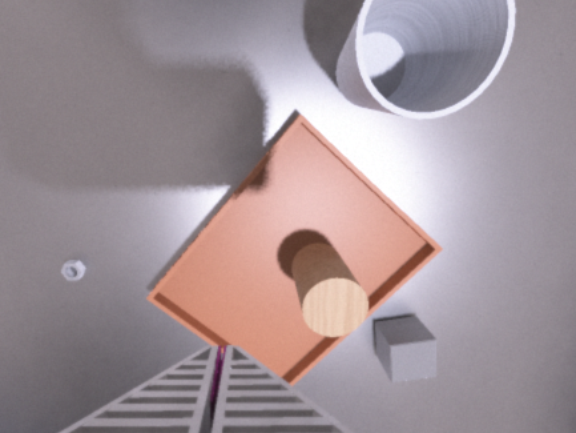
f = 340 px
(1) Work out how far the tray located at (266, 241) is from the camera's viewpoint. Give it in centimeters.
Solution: roughly 29 centimetres
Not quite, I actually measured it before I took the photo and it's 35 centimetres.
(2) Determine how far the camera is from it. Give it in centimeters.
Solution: 35 centimetres
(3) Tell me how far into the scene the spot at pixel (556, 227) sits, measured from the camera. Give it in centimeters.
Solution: roughly 38 centimetres
